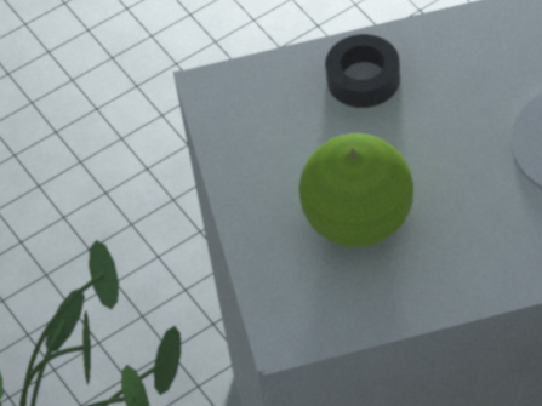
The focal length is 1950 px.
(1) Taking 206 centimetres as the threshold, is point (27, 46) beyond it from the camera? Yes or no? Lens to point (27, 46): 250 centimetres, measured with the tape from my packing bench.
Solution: yes
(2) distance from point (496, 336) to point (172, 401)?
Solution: around 65 centimetres
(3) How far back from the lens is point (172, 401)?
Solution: around 217 centimetres
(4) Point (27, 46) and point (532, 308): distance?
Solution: around 109 centimetres
